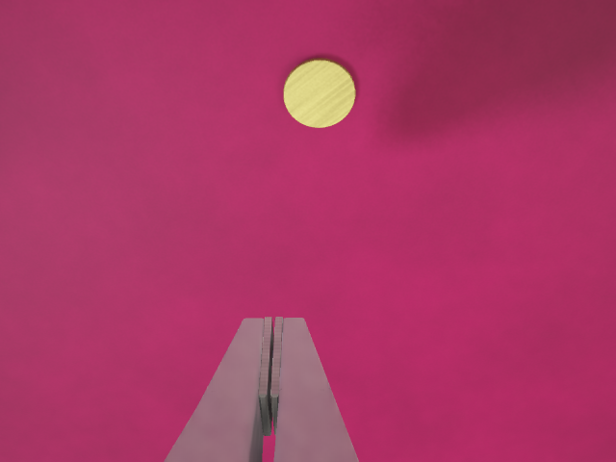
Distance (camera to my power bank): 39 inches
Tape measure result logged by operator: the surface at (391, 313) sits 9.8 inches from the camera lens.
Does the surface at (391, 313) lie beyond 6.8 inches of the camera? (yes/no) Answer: yes
